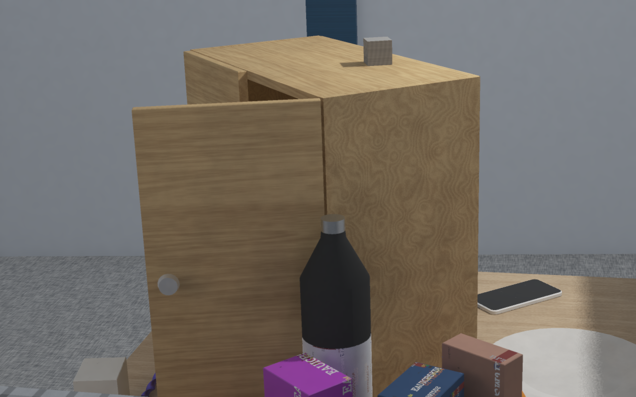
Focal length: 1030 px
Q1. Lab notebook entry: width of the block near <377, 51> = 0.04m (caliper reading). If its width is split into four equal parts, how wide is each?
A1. That would be 0.01m.

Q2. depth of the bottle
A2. 1.24m from the camera.

